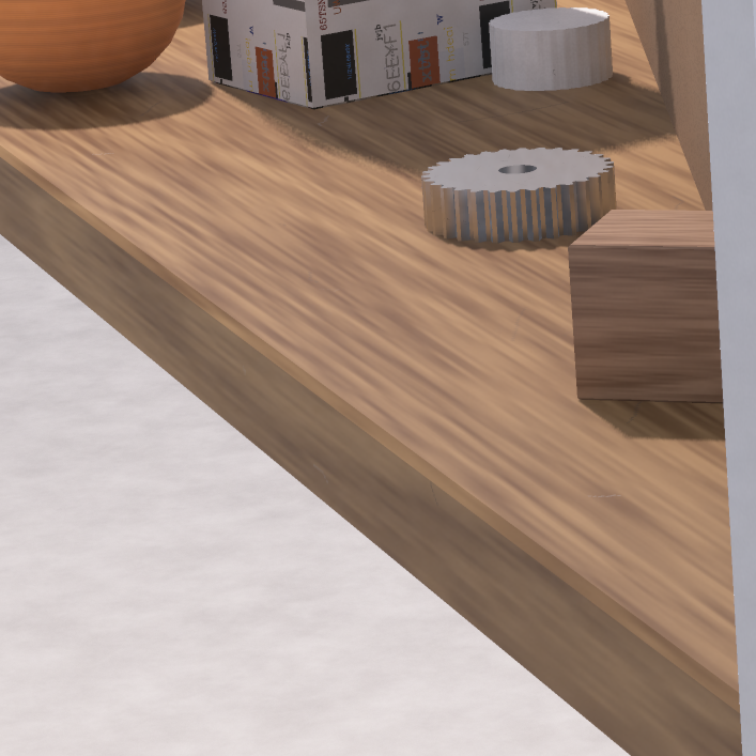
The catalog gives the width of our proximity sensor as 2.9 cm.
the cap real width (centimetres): 3.7
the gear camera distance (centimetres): 101
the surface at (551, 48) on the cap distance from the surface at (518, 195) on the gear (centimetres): 18.9
